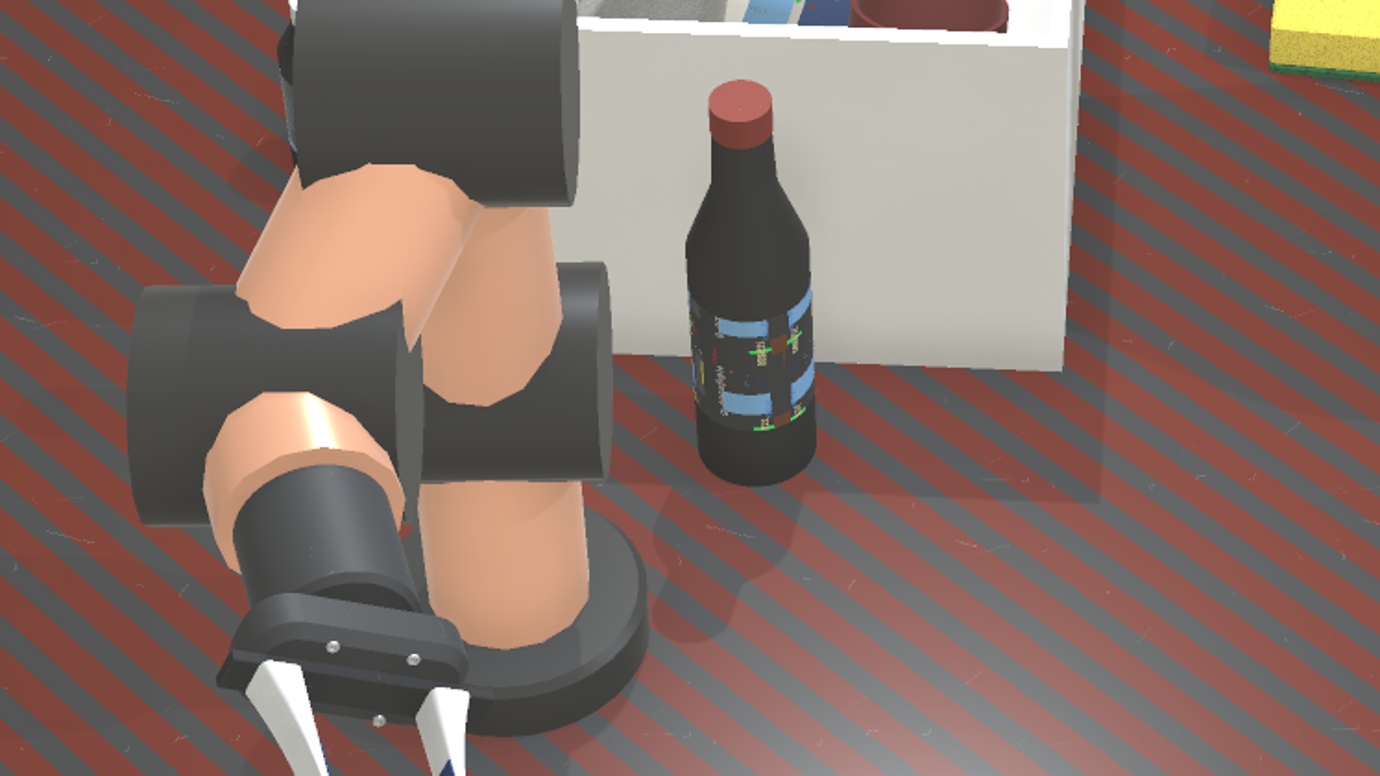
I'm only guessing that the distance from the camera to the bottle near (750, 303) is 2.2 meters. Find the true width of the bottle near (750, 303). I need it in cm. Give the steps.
Distance from the camera ≈ 207.3 cm
Opposite edges: (688, 285), (810, 280)
Size in pixels = √((810 - 688)² + (285 - 280)²) = 122 px
Focal length ≈ 4310 px
True size = distance from the camera · size in pixels / focal length = 207.3 · 122 / 4310 = 5.9 cm
